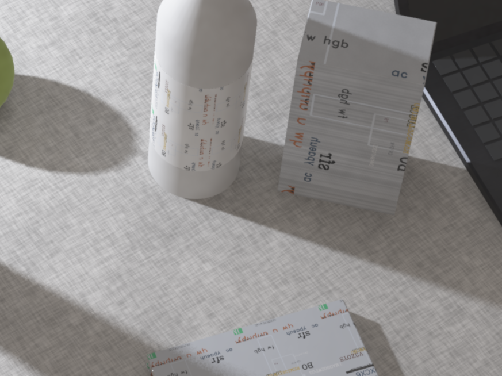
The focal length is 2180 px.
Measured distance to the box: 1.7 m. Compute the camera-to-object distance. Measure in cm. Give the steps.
Depth ≈ 170.0 cm (from the question)
There's nothing to calculate: the depth is 170.0 cm.
